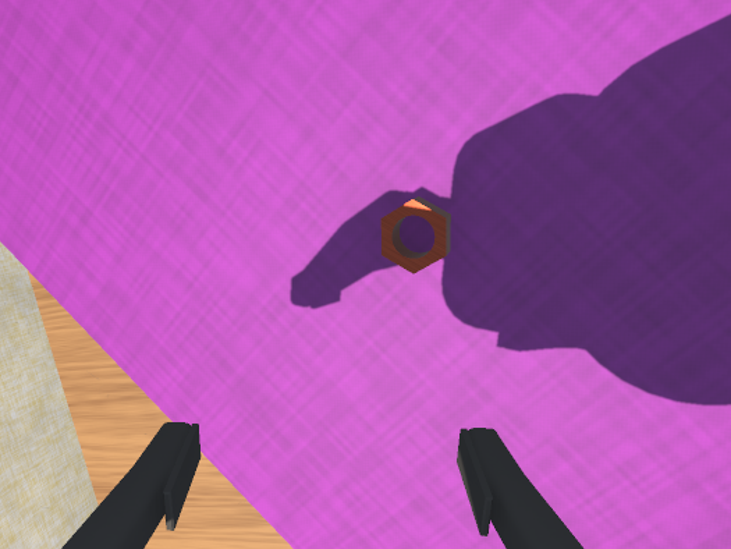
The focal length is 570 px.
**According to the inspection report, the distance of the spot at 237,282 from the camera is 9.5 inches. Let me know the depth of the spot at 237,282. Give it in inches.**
9.5 inches

